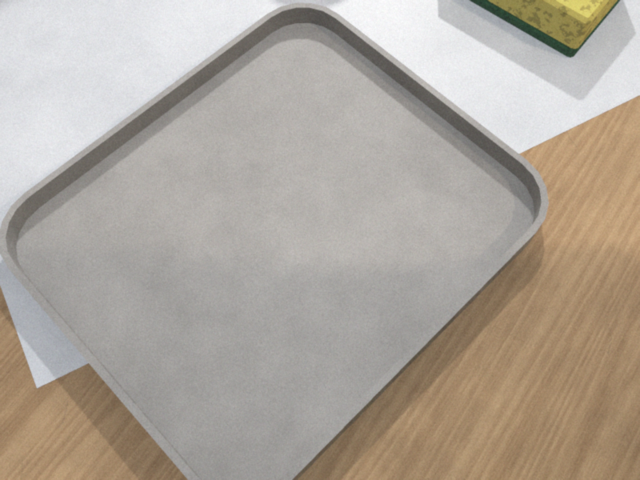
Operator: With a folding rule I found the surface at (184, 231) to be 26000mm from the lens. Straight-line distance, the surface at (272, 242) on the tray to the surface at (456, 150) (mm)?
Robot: 104mm
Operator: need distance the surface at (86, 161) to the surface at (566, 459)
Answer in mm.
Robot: 257mm
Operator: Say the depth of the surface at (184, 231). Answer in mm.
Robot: That 26000mm doesn't fit this picture. I'd estimate 328mm.
